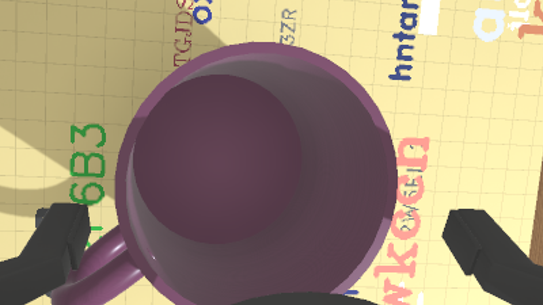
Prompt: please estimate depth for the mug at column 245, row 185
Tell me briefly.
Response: About 21.9 cm.

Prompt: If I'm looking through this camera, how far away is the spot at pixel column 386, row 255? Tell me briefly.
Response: The depth is 24.3 cm.

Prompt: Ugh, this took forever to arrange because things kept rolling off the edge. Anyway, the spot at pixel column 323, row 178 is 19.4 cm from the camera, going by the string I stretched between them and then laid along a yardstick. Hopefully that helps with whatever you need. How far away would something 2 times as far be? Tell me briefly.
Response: That would be 38.8 cm.

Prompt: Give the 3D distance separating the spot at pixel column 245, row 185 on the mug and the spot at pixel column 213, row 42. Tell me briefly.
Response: Straight line: 6.2 cm.

